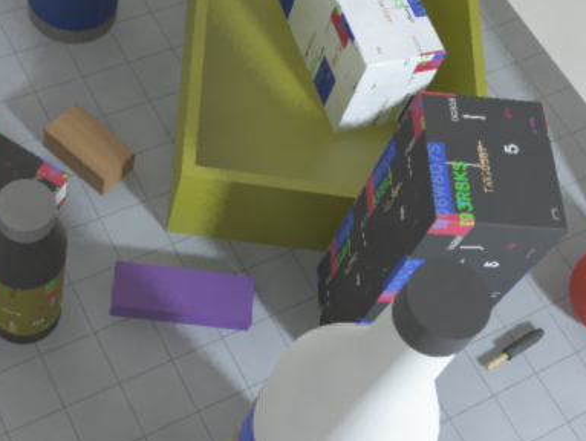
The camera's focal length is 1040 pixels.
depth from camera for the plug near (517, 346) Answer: 69.3 centimeters
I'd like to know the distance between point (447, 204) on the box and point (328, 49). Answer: 26.8 centimeters
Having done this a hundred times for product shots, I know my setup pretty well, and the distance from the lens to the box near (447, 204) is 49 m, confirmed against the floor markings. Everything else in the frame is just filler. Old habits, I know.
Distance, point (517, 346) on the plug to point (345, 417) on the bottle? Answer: 30.6 centimeters
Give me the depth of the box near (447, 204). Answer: That 49 m doesn't fit this picture. I'd estimate 48.9 centimeters.
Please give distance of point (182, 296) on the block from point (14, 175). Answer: 13.1 centimeters
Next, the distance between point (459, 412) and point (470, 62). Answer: 23.6 centimeters
